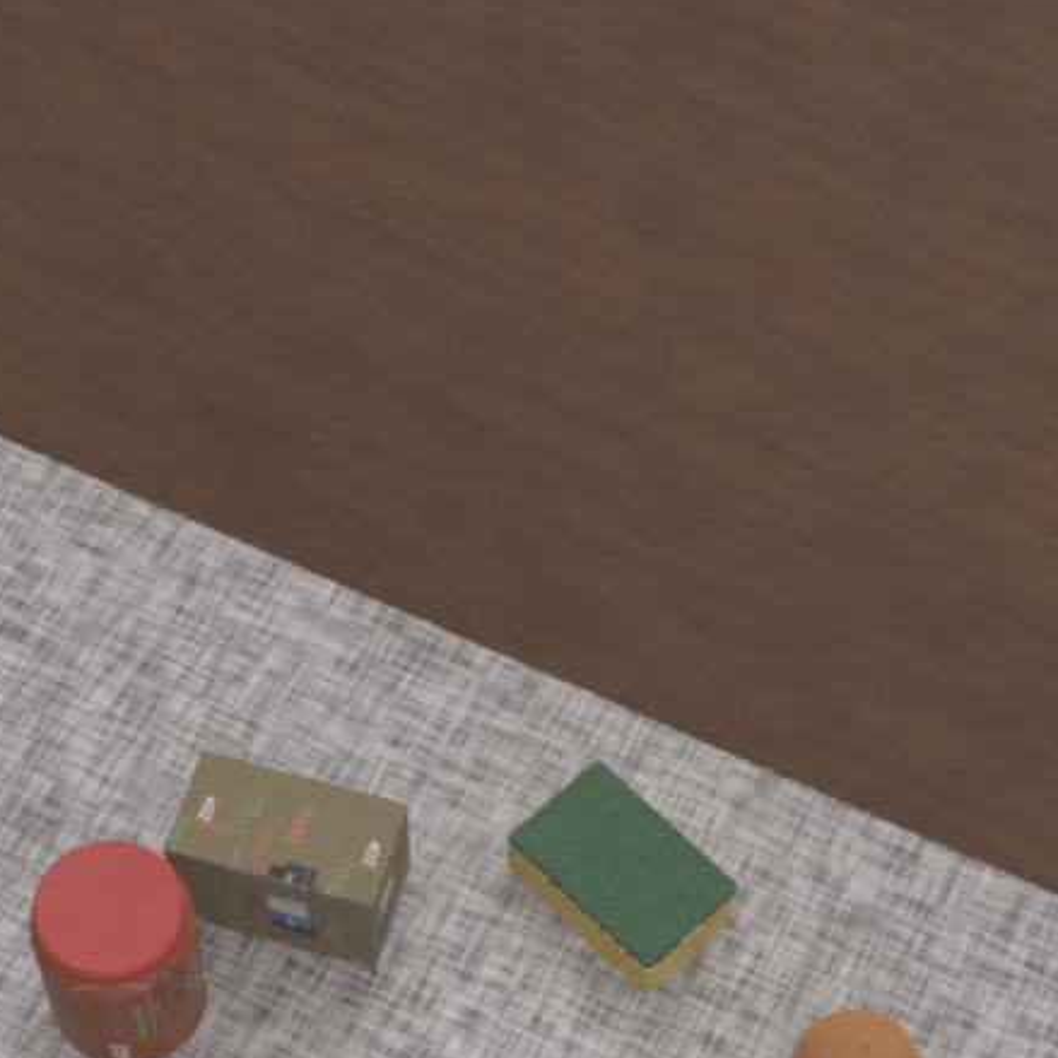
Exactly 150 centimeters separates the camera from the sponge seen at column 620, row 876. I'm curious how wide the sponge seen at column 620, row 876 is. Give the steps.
Depth = 150.0 cm, as given
Endpoints: (571, 928), (668, 824)
Size in the image = √((668 − 571)² + (928 − 824)²) = 142 px
Focal length ≈ 2760 px
Actual size = depth × size in the image ÷ focal length = 150.0 × 142 ÷ 2760 = 7.7 cm
